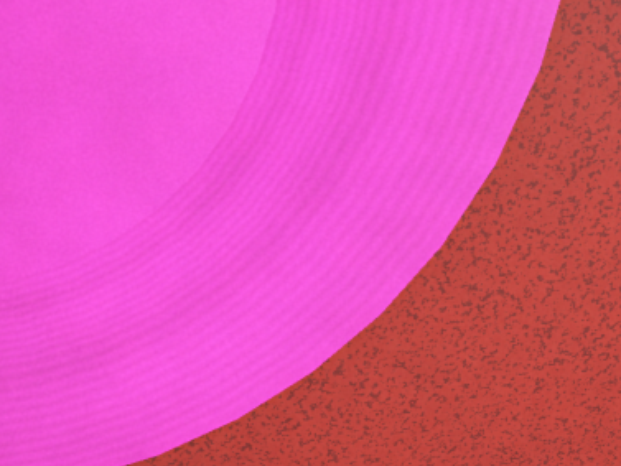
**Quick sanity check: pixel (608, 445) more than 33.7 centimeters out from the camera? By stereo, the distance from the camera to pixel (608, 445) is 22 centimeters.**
no

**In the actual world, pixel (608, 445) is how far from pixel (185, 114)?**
Measured point to point, pixel (608, 445) and pixel (185, 114) are 13.8 centimeters apart.

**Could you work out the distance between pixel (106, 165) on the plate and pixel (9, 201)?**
Measured in 3D, the distance from pixel (106, 165) on the plate to pixel (9, 201) is 1.7 centimeters.

